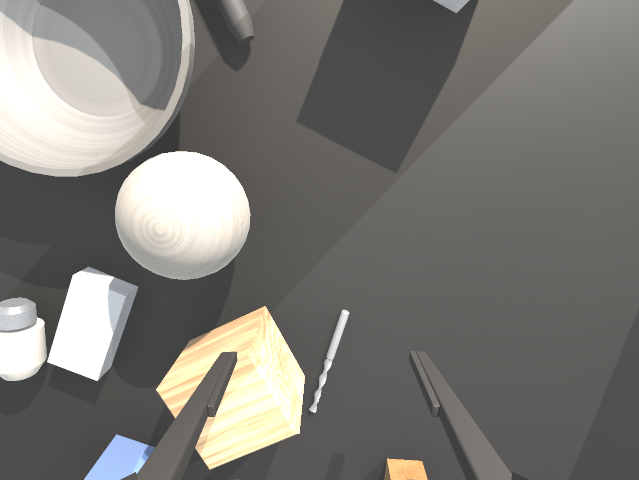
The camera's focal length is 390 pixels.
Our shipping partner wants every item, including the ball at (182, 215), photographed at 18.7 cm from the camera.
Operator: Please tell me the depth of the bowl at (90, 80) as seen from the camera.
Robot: about 18.5 cm
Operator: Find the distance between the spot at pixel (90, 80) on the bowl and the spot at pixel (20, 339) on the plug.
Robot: about 13.5 cm
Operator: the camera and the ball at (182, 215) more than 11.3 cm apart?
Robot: yep
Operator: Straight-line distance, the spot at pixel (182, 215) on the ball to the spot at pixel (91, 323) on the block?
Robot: about 10.3 cm
